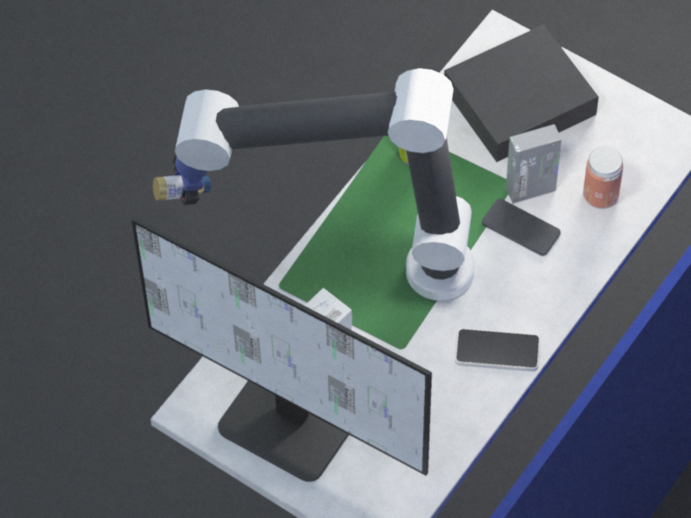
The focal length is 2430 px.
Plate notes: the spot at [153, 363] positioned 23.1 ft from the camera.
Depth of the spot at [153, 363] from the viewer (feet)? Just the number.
23.1
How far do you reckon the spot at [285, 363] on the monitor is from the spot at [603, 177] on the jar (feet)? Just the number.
3.3
